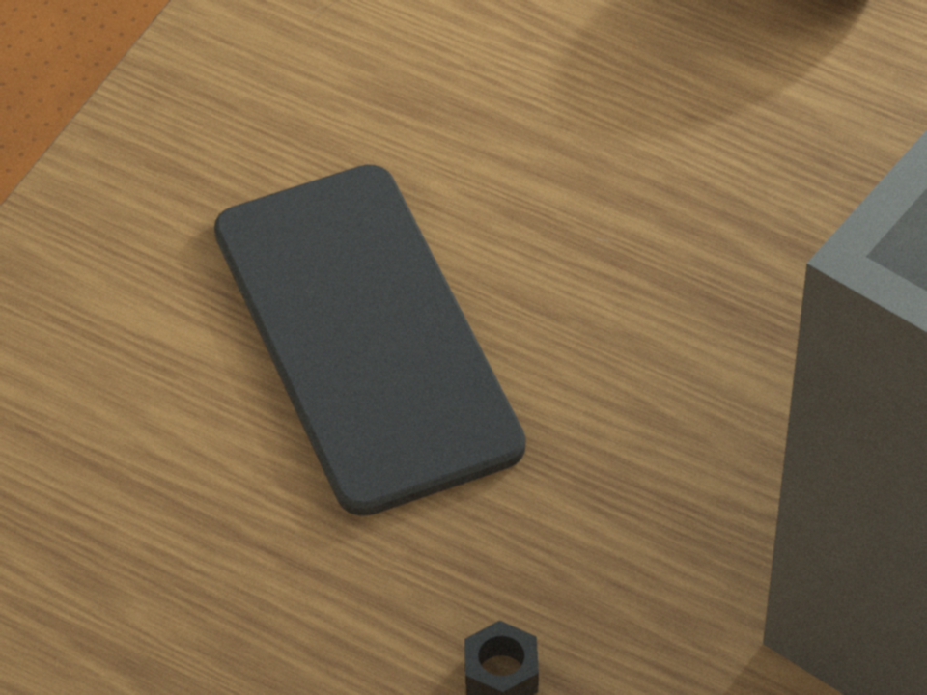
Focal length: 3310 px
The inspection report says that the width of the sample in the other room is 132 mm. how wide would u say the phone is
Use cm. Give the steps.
Distance ≈ 125.6 cm
Endpoints: (280, 378), (454, 297)
Size in pixels = √((454 − 280)² + (378 − 297)²) = 192 px
Physical size = distance × size in pixels ÷ focal length = 125.6 × 192 ÷ 3310 = 7.3 cm
